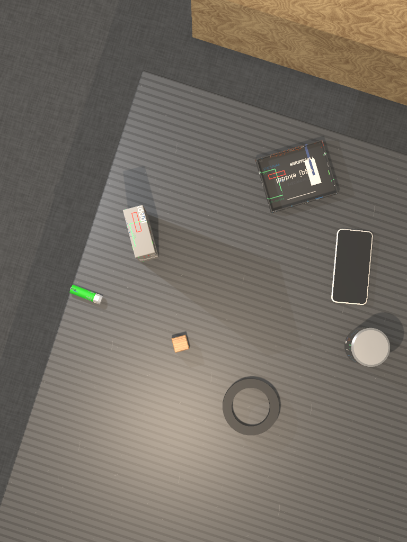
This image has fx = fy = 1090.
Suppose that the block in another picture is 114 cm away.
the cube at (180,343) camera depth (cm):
215
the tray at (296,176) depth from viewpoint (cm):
219
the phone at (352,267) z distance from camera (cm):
218
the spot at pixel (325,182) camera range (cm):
219
